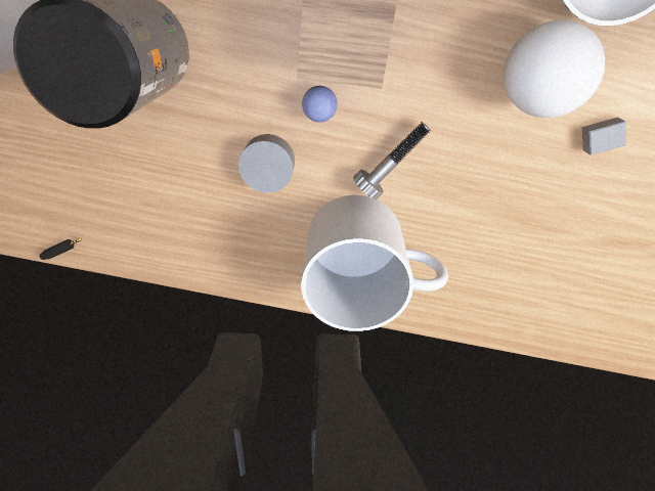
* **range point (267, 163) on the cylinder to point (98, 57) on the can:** 15.3 cm
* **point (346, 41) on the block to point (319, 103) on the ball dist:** 6 cm
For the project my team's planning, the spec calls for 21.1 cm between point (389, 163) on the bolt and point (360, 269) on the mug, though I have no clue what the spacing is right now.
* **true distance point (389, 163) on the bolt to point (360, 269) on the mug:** 12 cm
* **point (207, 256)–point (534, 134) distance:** 32.3 cm
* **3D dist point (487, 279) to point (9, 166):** 46.7 cm
